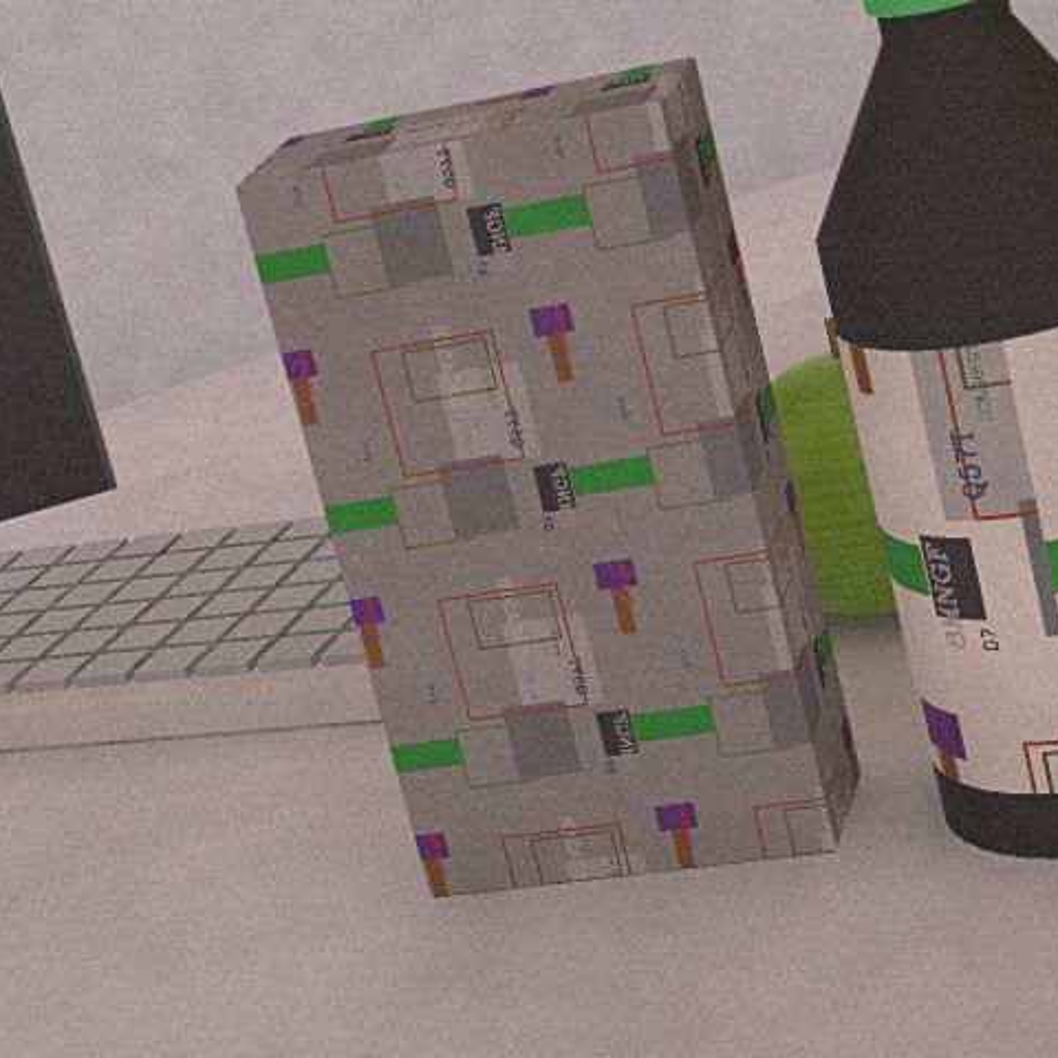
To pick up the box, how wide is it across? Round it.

10 centimeters

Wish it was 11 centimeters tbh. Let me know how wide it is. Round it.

10 centimeters

